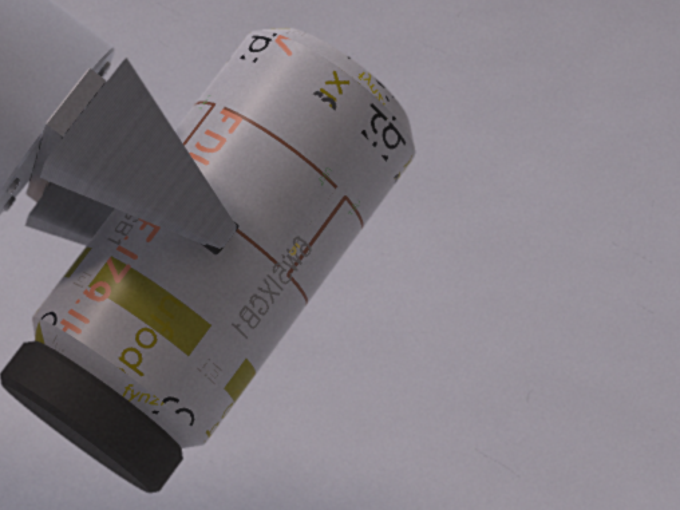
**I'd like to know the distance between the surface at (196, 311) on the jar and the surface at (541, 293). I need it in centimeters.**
37.2 centimeters.

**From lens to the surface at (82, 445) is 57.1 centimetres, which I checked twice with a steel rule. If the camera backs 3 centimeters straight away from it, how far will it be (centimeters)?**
60.1 centimeters.

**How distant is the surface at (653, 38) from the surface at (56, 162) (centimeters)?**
65.3 centimeters.

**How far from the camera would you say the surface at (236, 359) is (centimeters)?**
55.7 centimeters.

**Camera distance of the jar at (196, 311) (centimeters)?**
54.8 centimeters.

